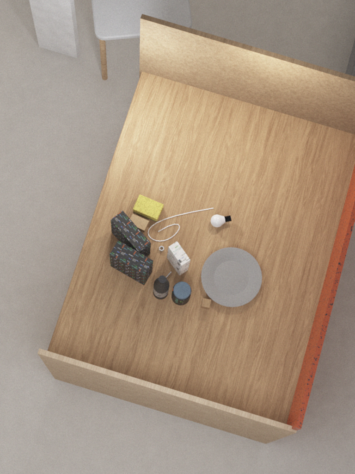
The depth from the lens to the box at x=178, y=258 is 358 centimetres.
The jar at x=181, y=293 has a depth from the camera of 360 centimetres.
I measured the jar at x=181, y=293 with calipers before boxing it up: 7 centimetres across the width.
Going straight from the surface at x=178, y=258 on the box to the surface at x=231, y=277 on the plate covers 28 centimetres.
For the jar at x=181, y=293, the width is 7 centimetres.
